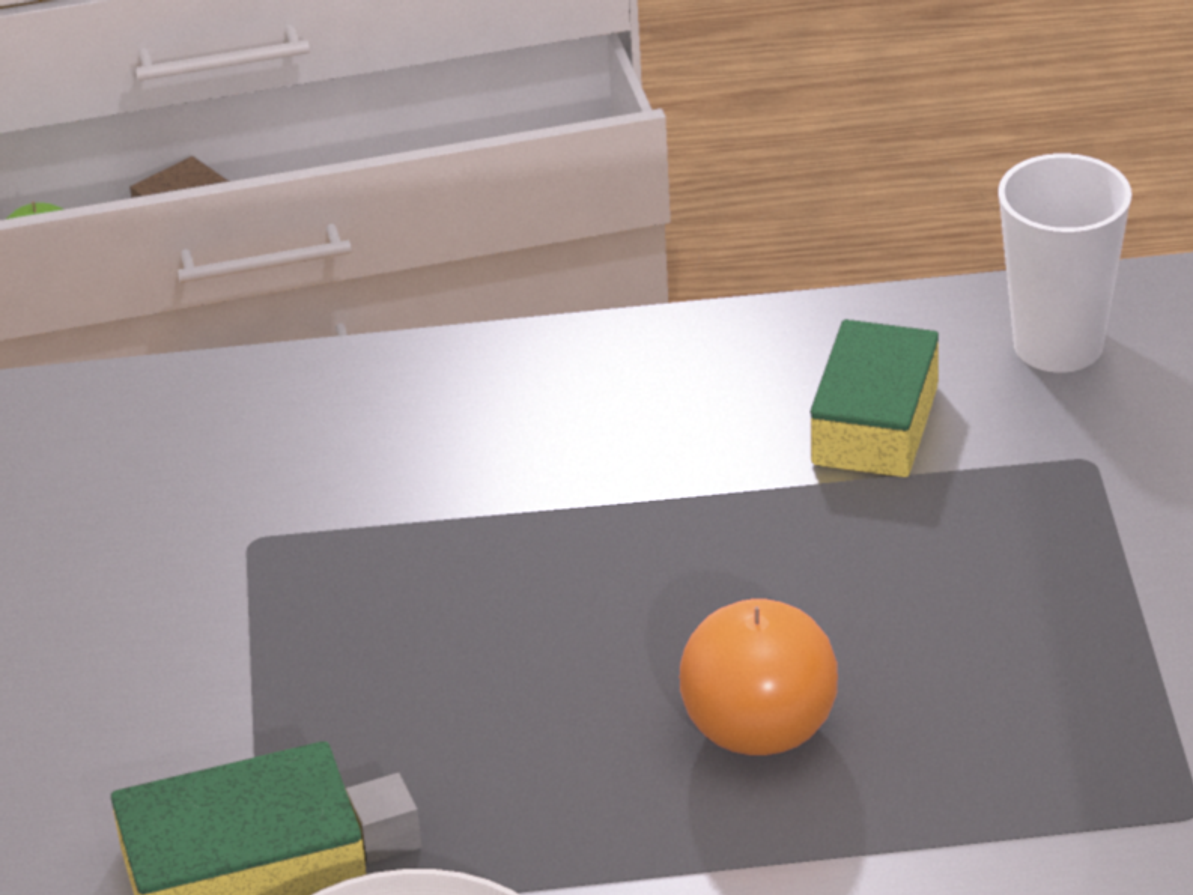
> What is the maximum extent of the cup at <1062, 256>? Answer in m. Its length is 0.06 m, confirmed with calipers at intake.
0.06 m.
